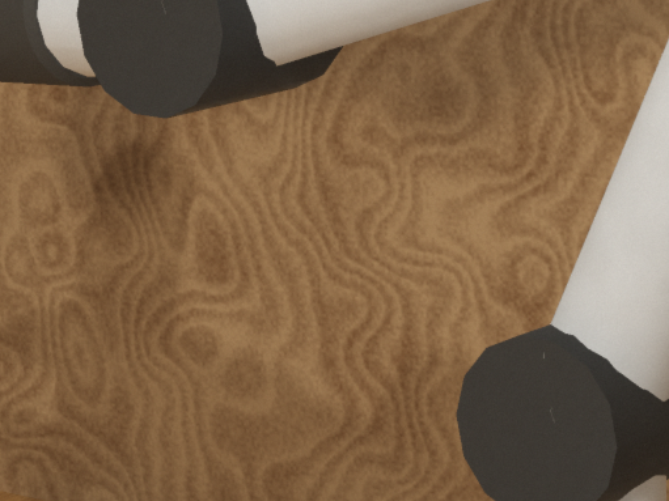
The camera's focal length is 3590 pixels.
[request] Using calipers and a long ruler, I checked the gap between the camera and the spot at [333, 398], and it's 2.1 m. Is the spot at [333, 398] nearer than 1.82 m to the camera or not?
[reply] No.
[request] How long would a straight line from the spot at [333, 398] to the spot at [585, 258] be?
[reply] 0.5 m.
